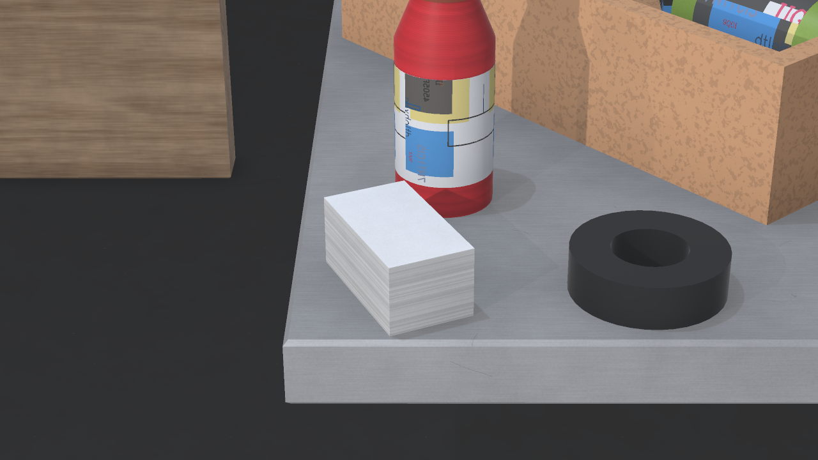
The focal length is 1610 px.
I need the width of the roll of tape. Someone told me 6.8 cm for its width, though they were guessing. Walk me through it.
Distance from the camera ≈ 64.3 cm
Opposite edges: (568, 263), (729, 276)
Apparent size = √((729 - 568)² + (276 - 263)²) = 162 px
True size = distance from the camera × apparent size / focal length = 64.3 × 162 / 1610 = 6.5 cm
